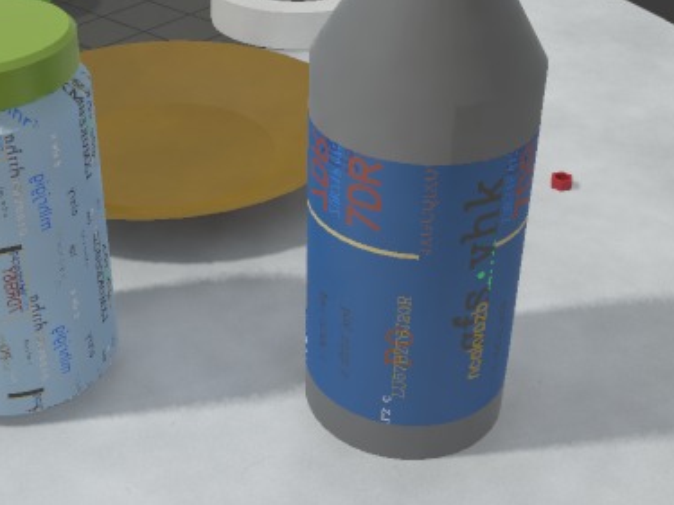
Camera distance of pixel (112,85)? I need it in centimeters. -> 55.6
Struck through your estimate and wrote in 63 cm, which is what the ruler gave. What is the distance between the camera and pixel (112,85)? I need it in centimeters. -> 63
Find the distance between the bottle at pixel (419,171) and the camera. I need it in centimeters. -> 32.3
